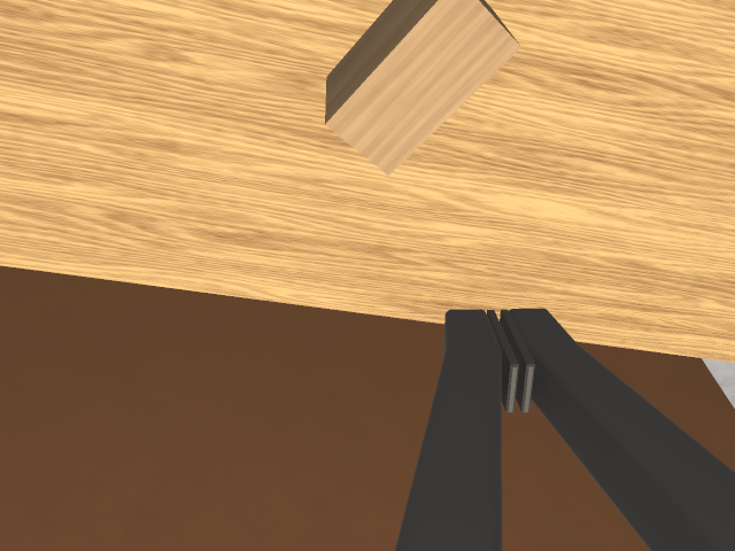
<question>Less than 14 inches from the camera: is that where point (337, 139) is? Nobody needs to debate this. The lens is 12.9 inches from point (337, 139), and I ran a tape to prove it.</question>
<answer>Yes</answer>
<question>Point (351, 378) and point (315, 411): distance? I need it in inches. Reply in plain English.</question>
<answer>2.8 inches</answer>
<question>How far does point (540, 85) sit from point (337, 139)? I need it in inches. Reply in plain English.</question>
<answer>Straight line: 4.5 inches.</answer>
